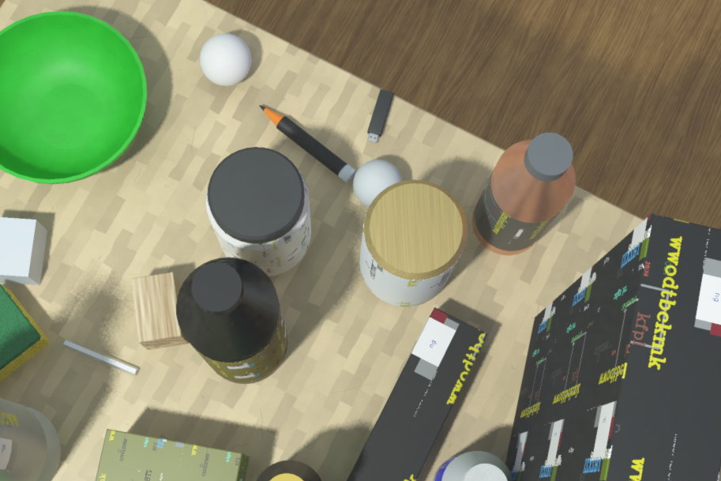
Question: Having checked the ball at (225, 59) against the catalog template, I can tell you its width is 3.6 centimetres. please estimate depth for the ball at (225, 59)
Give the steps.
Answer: Physical span ≈ 3.6 cm (your figure)
Opposite edges: (200, 59), (250, 59)
Span in the image = 250 - 200 = 50 px
Focal length ≈ 1010 px
Depth = focal length * physical span / span in the image = 1010 * 3.6 / 50 = 72.7 cm
